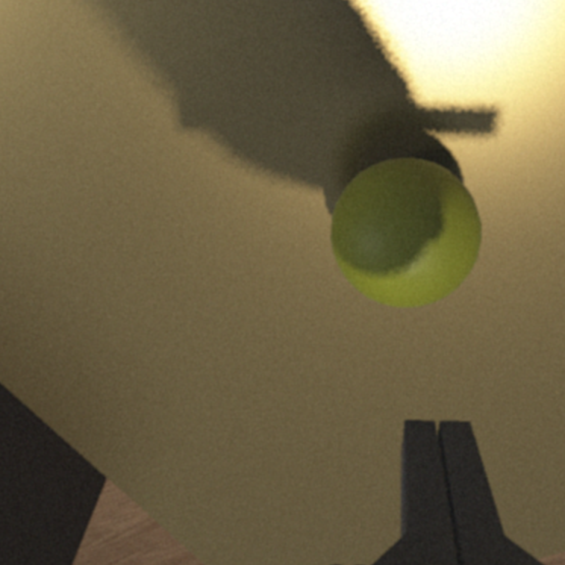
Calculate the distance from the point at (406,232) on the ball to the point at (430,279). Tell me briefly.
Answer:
Approximately 0.8 inches.
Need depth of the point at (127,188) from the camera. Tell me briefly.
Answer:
The camera is 11 inches from the point at (127,188).
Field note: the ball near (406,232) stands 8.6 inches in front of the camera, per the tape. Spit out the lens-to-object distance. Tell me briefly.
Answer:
The stated value is 8.6 inches.
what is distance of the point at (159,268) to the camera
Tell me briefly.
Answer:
12 inches.
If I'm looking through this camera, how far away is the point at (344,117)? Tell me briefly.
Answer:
That's 9.9 inches.
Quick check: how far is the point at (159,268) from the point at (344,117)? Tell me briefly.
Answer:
It comes to 4.4 inches.
